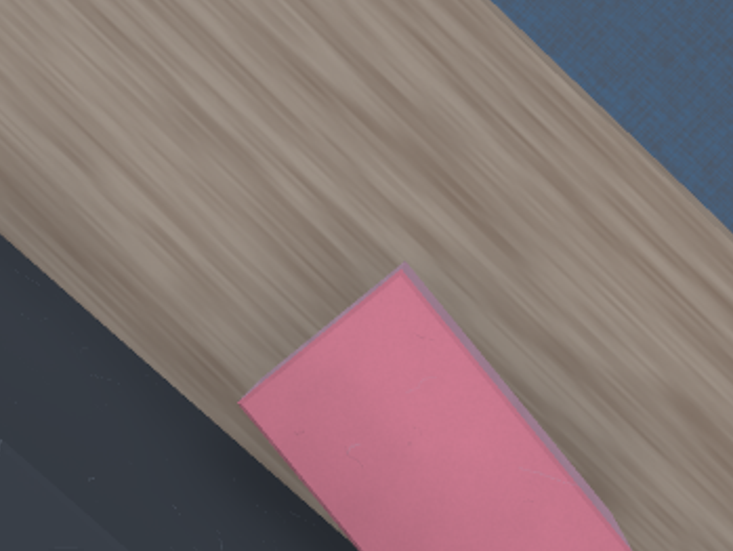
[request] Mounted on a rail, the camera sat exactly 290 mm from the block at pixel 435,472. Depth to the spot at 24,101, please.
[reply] approx. 332 mm
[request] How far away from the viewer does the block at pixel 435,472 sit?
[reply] 290 mm
